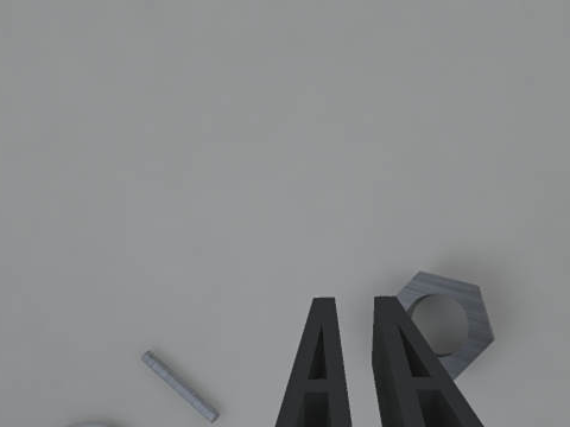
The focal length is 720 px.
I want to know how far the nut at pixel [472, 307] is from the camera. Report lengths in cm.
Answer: 23.2
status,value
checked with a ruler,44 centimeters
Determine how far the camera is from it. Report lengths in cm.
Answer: 44
